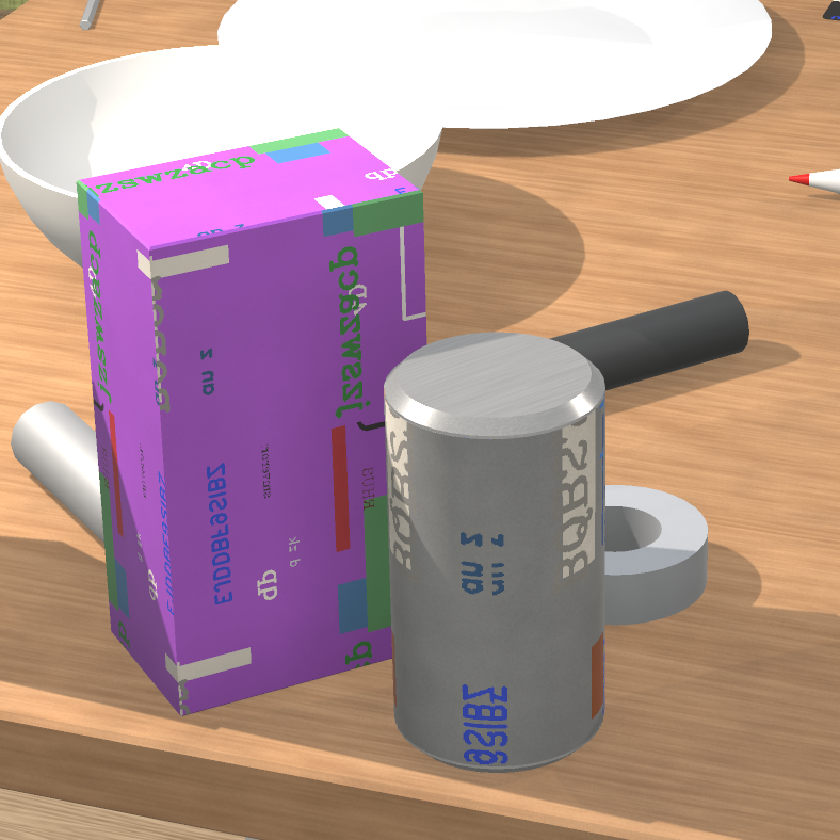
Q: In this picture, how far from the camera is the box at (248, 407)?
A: 98.6 cm, roughly.
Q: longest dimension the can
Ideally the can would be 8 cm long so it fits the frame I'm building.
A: It's 13.4 cm long.
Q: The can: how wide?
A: About 6.5 cm.
